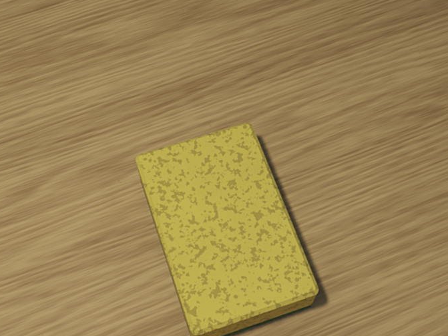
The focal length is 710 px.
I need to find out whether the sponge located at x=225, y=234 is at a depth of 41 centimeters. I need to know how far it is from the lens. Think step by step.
Physical size ≈ 7.1 cm
Opposite edges: (163, 252), (286, 211)
Apparent size = √((286 - 163)² + (252 - 211)²) = 130 px
Depth = focal length · physical size / apparent size = 710 · 7.1 / 130 = 38.8 cm
